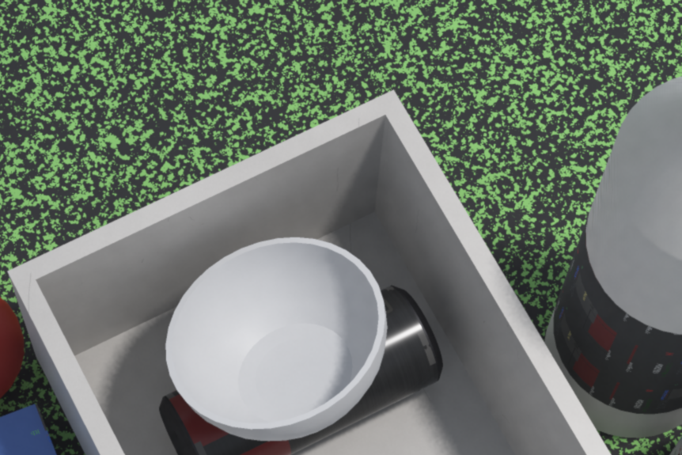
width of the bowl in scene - 10.5 centimetres
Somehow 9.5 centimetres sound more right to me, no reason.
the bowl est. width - 10.5 centimetres
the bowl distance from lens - 99.6 centimetres
